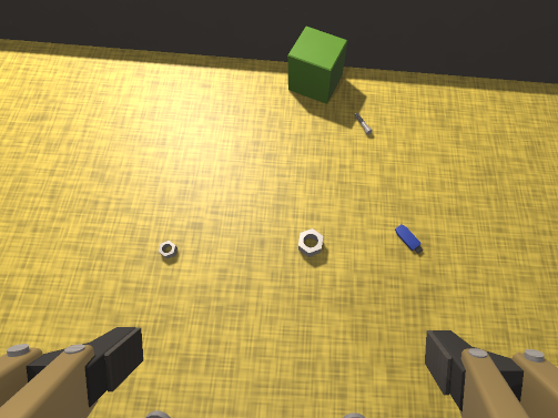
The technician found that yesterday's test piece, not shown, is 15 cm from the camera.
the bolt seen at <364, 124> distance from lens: 47 cm
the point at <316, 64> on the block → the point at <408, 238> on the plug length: 24 cm
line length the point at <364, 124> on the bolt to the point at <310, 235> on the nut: 17 cm
